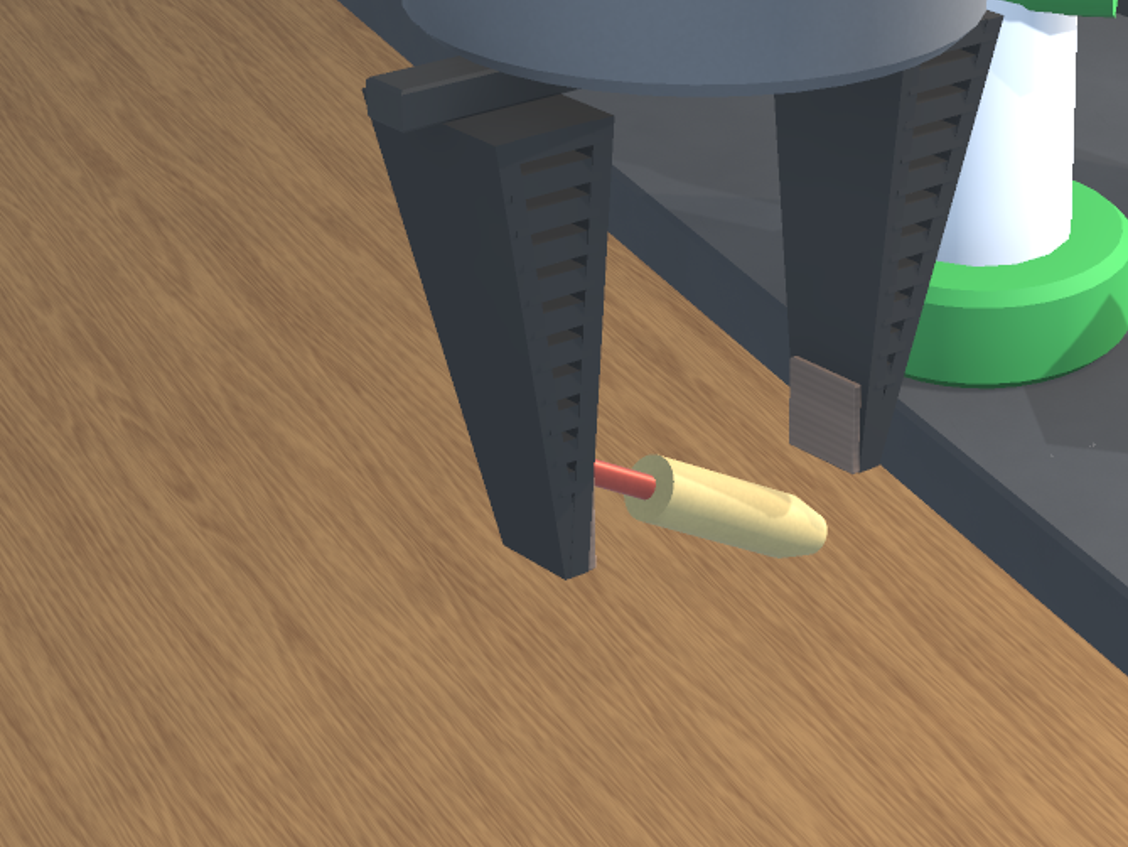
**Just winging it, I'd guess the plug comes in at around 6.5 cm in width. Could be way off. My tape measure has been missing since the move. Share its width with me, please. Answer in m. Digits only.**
0.01

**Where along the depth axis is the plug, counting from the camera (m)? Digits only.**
0.49

